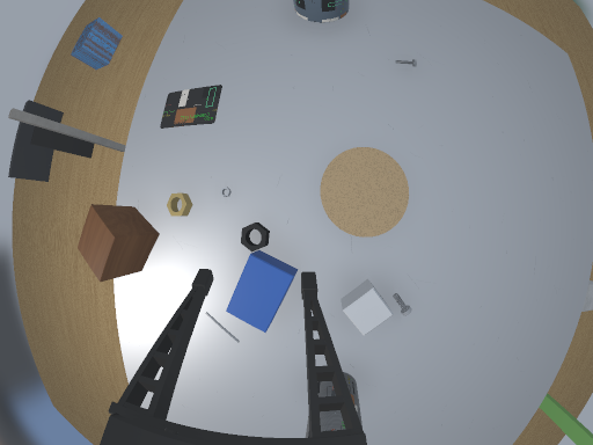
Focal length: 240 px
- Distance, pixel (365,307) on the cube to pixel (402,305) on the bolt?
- ~5.3 centimetres
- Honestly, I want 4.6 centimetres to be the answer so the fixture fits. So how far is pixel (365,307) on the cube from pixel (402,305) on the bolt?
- ~5.3 centimetres
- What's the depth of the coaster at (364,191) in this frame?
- ~22.7 centimetres
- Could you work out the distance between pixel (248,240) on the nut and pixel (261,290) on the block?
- ~5.4 centimetres
